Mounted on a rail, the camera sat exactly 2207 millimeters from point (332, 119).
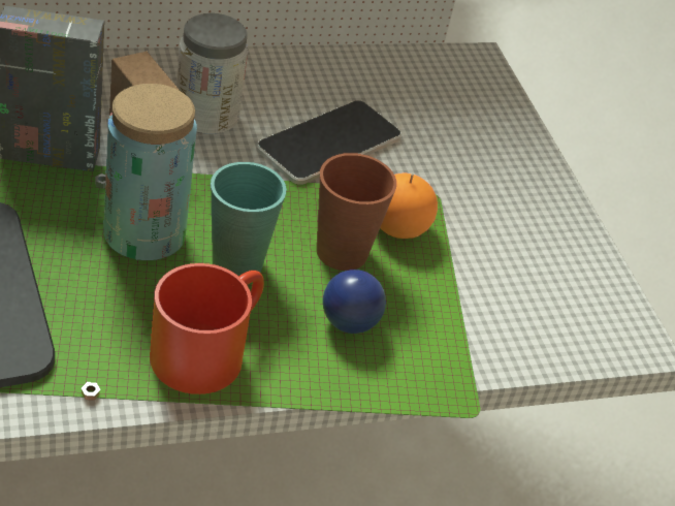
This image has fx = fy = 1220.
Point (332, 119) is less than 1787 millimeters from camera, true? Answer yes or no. no
